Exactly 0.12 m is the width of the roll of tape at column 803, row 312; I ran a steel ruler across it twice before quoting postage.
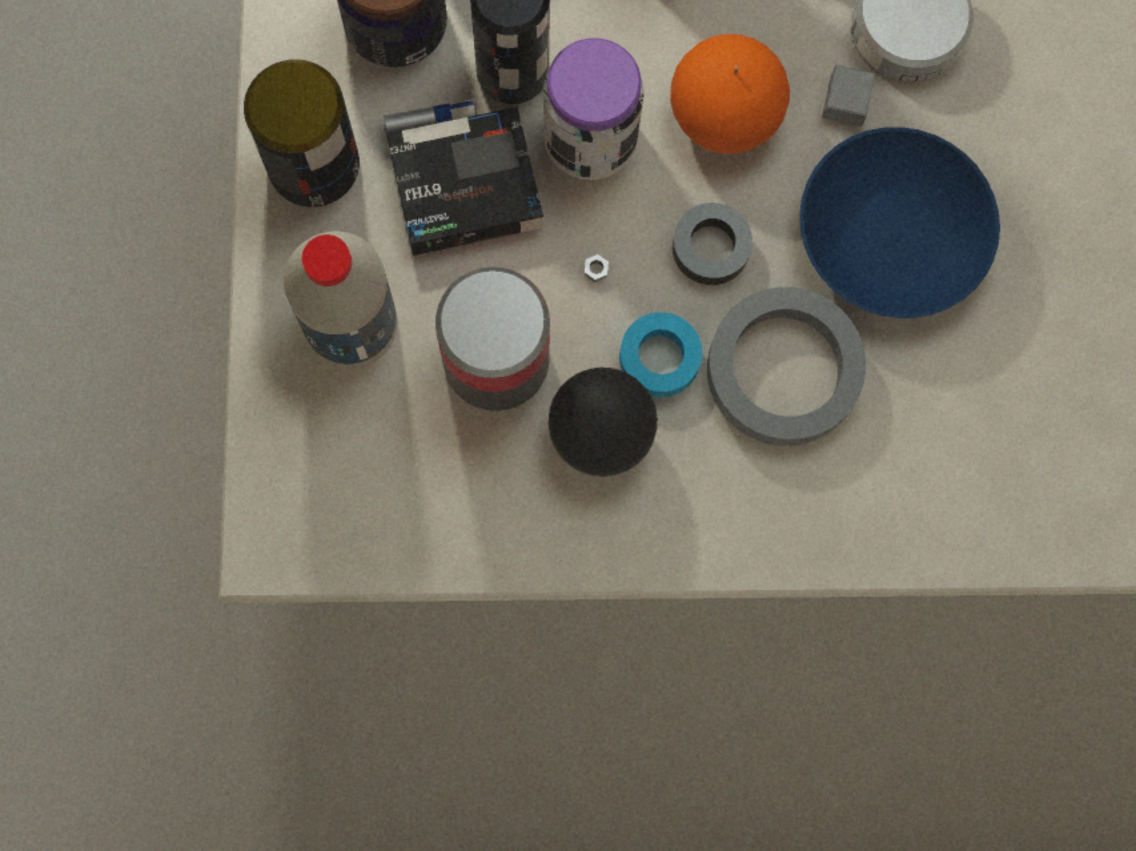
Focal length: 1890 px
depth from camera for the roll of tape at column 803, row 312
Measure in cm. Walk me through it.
Real span = 12.0 cm (your figure)
Edges: (716, 331), (856, 401)
Span in pixels = √((856 - 716)² + (401 - 331)²) = 157 px
Distance = focal length · real span / span in pixels = 1890 · 12.0 / 157 = 144.5 cm
